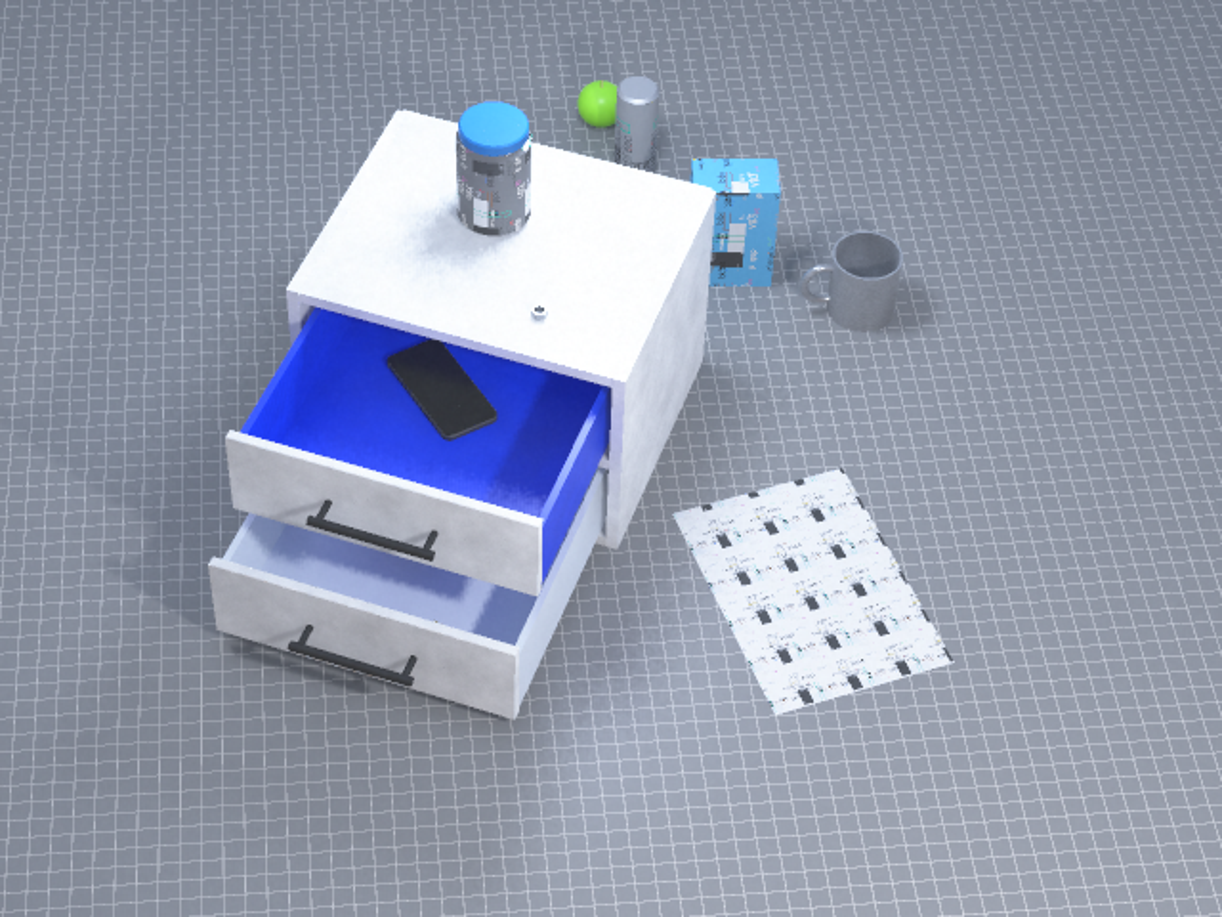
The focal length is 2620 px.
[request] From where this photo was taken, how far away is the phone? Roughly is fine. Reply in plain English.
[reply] In camera coordinates, the phone has a depth of 2.9 m.
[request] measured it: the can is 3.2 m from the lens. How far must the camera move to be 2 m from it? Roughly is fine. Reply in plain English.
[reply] It works out to 1.2 m.
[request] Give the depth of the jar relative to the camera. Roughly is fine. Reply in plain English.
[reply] The distance from the camera to the jar is 2.7 m.
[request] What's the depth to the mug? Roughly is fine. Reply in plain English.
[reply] The mug is at a depth of 3.1 m.
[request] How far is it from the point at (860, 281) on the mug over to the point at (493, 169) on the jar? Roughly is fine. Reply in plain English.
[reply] A string stretched from the point at (860, 281) on the mug to the point at (493, 169) on the jar would measure 0.5 m.
